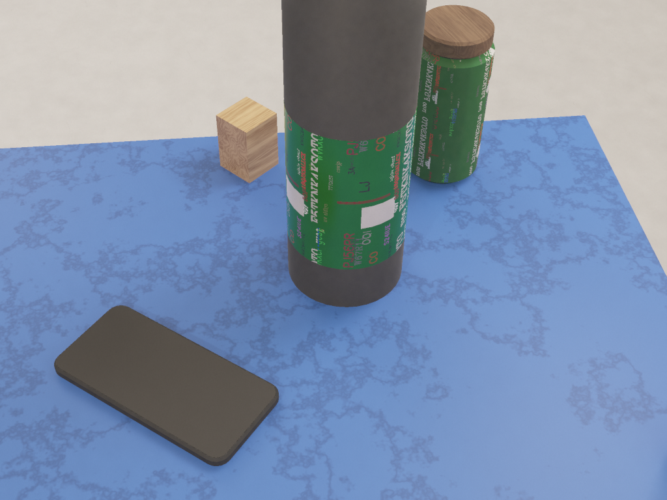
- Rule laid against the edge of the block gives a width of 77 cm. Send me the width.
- It looks closer to 5 cm, so I'd double-check that 77 cm.
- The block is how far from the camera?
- 77 cm
